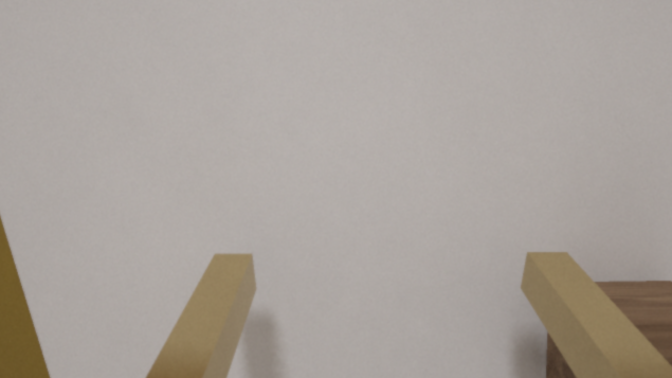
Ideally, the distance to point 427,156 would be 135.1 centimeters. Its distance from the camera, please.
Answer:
approximately 12.8 centimeters
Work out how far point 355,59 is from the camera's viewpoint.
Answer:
approximately 12.5 centimeters
